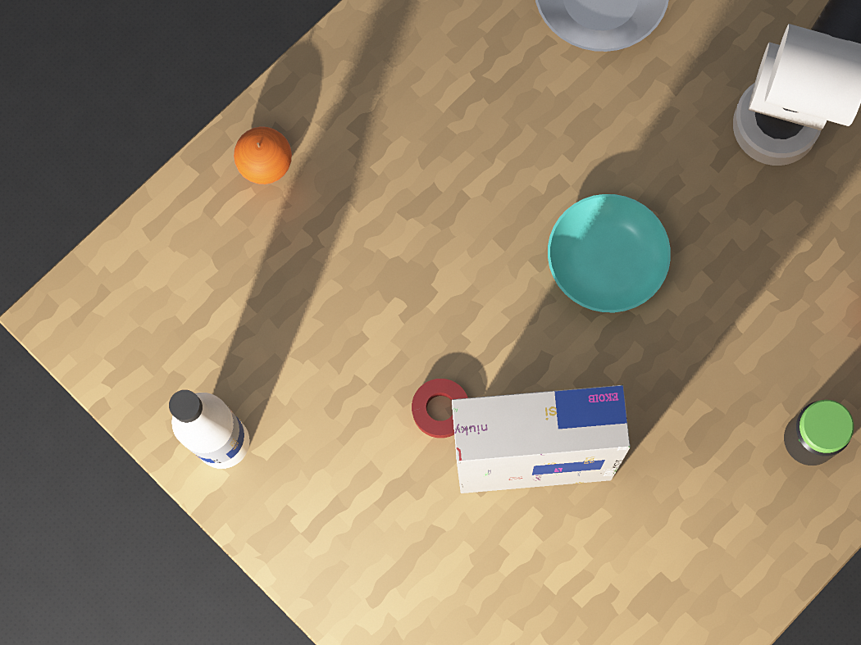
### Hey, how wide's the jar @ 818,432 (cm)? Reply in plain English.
6cm or so.

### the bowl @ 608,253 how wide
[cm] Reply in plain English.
14cm or so.

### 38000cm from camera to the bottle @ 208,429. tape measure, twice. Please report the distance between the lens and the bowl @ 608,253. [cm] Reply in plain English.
181cm, roughly.

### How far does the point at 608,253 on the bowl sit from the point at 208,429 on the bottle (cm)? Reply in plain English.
It's about 51cm.

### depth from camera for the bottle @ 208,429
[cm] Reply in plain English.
38000cm can't be right. It looks like about 159cm.

